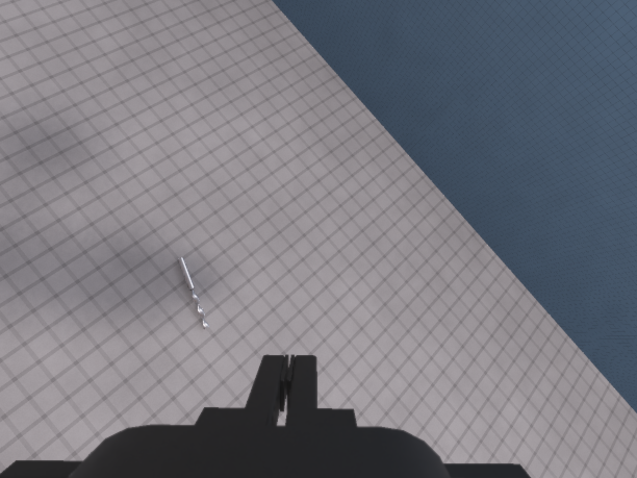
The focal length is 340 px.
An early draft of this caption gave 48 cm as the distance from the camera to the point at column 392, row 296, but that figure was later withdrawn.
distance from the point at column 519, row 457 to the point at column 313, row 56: 41 cm.
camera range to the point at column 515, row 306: 33 cm.
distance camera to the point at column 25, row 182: 25 cm.
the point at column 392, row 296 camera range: 30 cm.
